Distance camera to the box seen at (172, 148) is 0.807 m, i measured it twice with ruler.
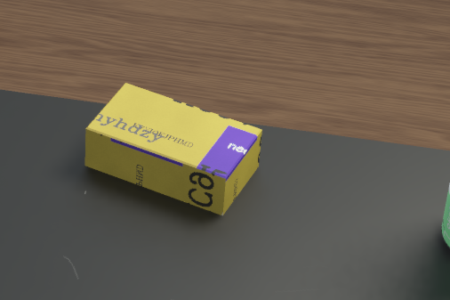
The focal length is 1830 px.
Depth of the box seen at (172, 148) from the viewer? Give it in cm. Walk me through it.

Depth: about 80.7 cm (as stated)
No estimate is needed, so the answer is 80.7 cm.
